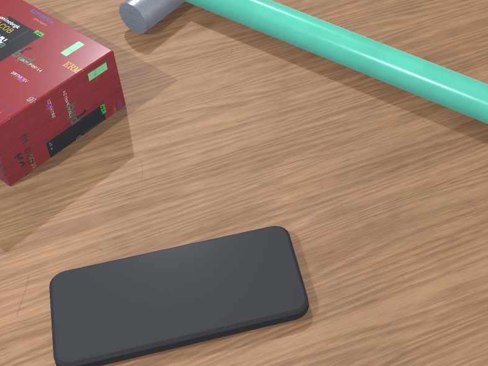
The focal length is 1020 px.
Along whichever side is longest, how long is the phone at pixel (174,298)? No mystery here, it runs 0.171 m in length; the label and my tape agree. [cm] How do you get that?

Actual size = 17.1 cm (as stated)
There's nothing to calculate: the length is 17.1 cm.
